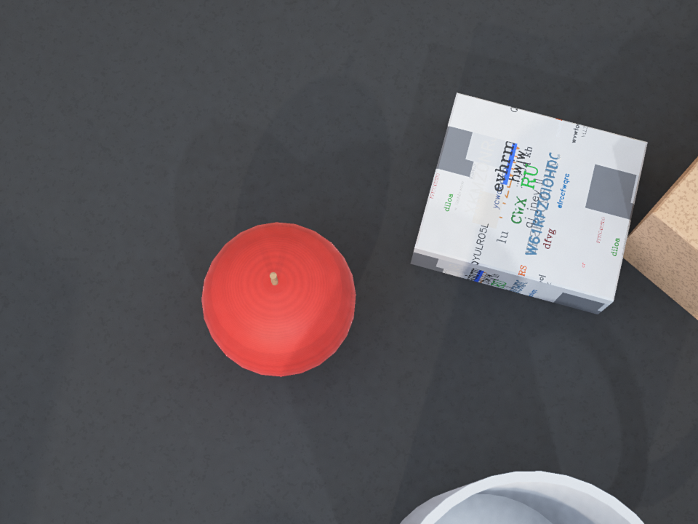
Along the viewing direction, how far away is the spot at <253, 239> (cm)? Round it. Roughly 38 cm
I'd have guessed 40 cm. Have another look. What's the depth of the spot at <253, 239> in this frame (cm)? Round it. Roughly 38 cm
